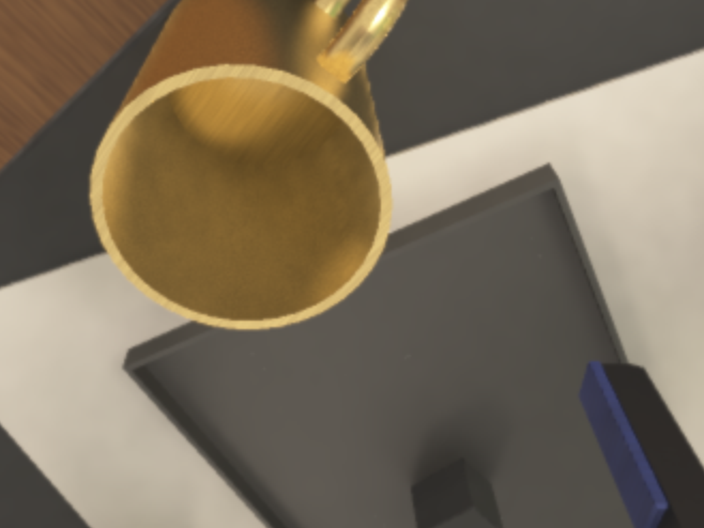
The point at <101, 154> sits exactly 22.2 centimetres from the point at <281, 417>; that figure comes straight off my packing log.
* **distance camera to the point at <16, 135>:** 90.5 centimetres
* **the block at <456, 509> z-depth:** 37.1 centimetres
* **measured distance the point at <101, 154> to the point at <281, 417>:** 22.2 centimetres
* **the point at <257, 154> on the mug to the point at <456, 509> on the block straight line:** 20.9 centimetres
